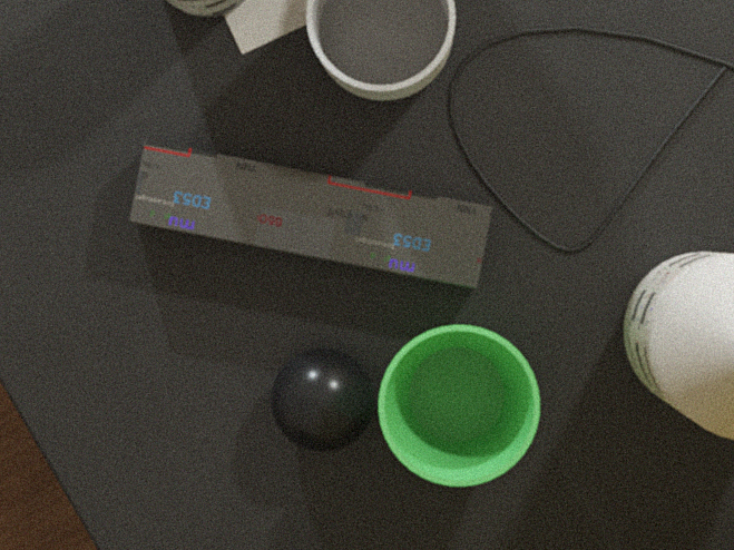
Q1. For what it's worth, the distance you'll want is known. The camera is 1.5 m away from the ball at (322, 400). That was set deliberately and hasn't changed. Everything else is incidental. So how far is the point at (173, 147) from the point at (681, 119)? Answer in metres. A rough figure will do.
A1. ~0.3 m

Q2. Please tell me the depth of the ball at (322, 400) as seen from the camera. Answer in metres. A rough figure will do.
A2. 1.5 m

